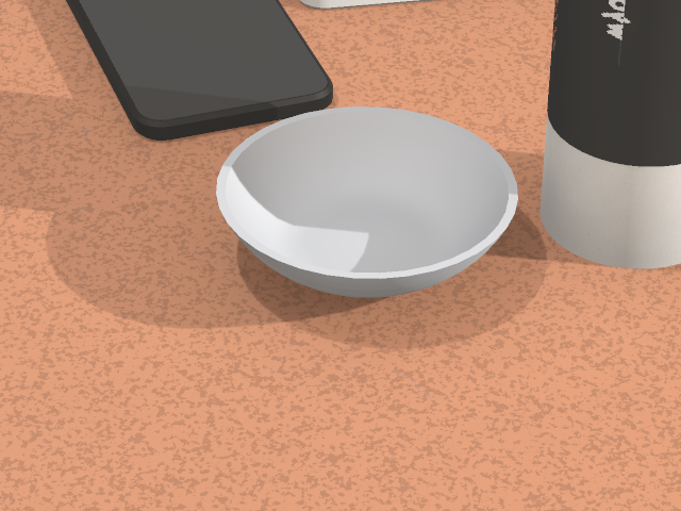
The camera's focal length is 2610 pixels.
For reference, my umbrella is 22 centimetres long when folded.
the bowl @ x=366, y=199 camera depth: 86.8 centimetres
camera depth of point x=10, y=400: 78.7 centimetres
